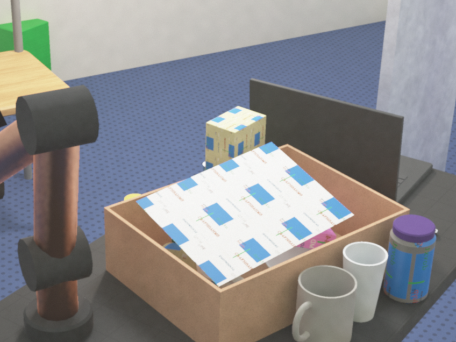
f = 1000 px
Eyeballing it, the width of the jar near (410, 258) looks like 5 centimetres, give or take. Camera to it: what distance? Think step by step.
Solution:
True size: about 7.0 cm
Edges: (387, 256), (432, 262)
Apparent size = sqrt((432 - 387)^2 + (262 - 256)^2) = 45 px
Distance from the camera = focal length * true size / apparent size = 1000 * 7.0 / 45 = 155.6 cm
